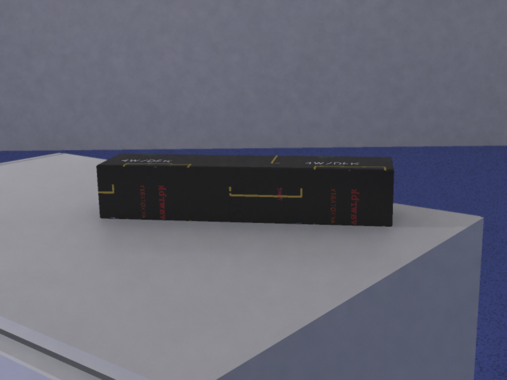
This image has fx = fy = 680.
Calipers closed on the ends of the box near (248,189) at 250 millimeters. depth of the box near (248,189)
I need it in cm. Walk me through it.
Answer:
True span = 25.0 cm (as stated)
Edge pixels: (98, 183), (393, 192)
Apparent span = √((393 - 98)² + (192 - 183)²) = 295 px
Depth = focal length · true span / apparent span = 680 · 25.0 / 295 = 57.6 cm
